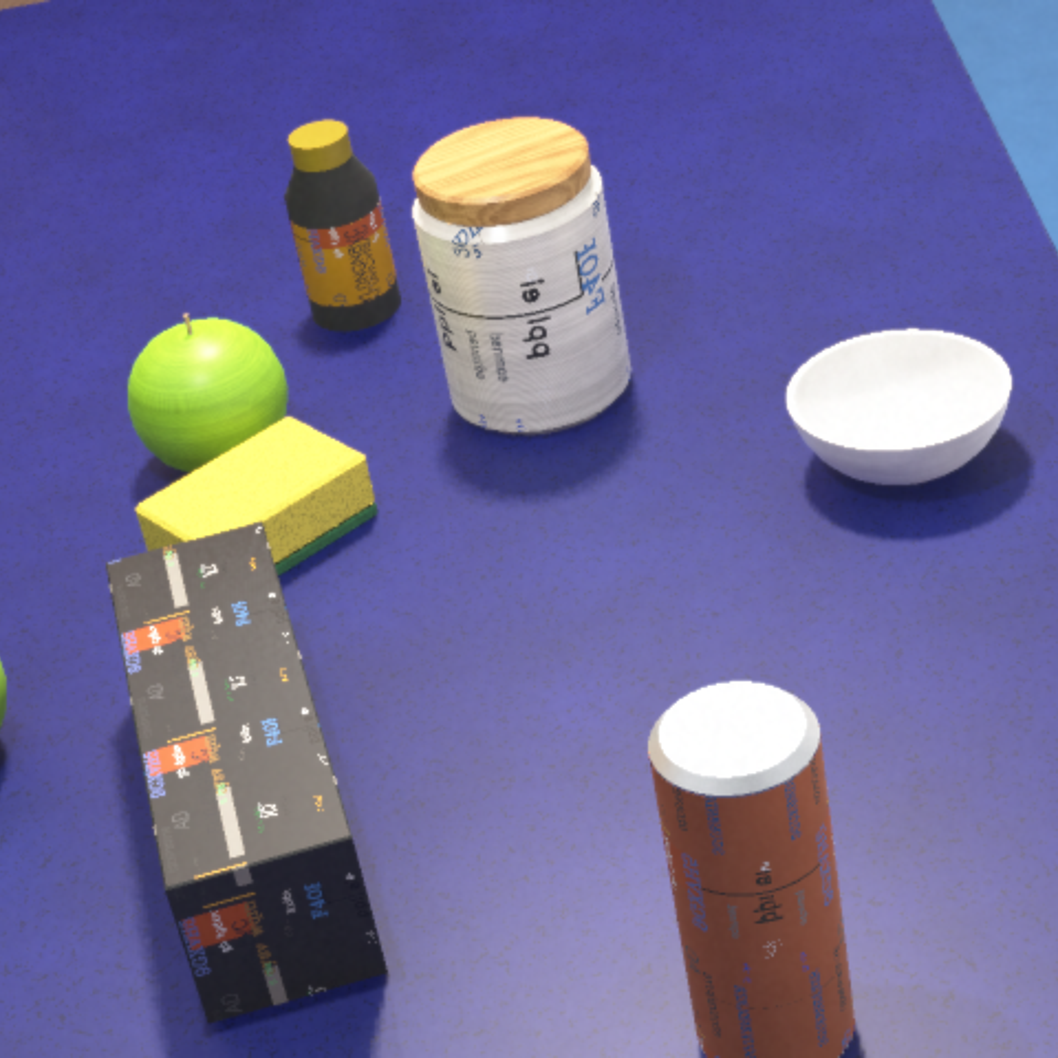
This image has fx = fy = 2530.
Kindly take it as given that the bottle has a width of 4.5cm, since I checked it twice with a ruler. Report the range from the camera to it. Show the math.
Real size = 4.5 cm (as stated)
Edges: (295, 235), (383, 215)
Size in the image = √((383 − 295)² + (235 − 215)²) = 90 px
Depth = focal length × real size ÷ size in the image = 2530 × 4.5 ÷ 90 = 126.5 cm
